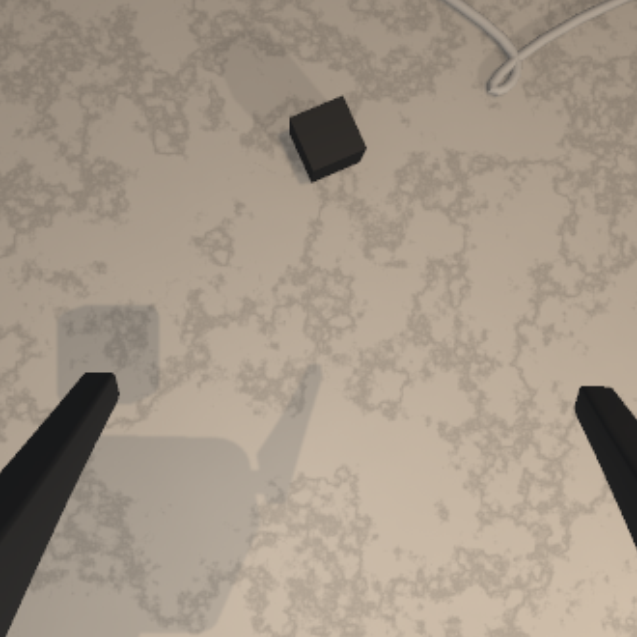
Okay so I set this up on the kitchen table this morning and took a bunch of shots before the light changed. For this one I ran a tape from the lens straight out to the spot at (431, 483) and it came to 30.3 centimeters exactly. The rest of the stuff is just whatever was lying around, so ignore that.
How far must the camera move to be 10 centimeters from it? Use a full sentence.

It works out to 20.3 centimeters.

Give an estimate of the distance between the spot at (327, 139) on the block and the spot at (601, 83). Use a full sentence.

A string stretched from the spot at (327, 139) on the block to the spot at (601, 83) would measure 16.6 centimeters.

